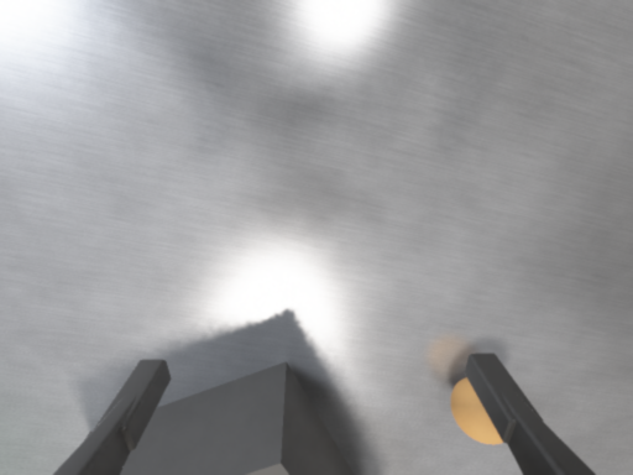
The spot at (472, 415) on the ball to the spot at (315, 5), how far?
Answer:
23.9 cm.
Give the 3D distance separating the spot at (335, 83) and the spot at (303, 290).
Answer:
11.3 cm.
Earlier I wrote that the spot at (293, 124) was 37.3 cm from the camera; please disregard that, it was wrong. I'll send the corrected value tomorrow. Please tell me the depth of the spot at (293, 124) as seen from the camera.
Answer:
14.8 cm.
